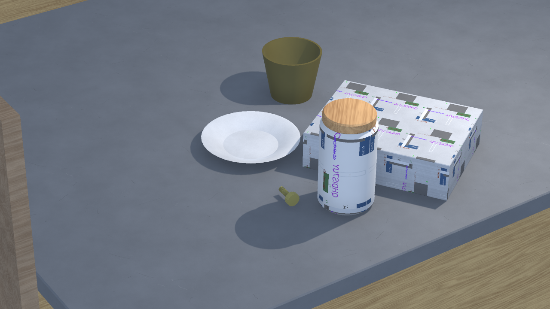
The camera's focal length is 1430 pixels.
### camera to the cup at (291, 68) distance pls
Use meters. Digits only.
2.14

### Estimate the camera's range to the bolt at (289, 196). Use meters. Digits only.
1.94

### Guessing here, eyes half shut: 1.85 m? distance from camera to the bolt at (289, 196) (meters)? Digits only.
1.94

